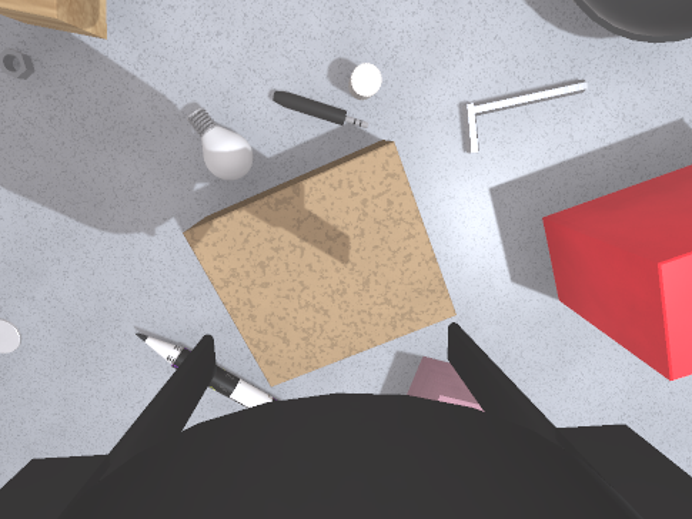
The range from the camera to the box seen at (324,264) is 20.7 centimetres.
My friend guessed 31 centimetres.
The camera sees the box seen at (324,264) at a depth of 20.7 centimetres.
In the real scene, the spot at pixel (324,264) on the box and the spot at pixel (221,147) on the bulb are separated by 8.2 centimetres, point to point.
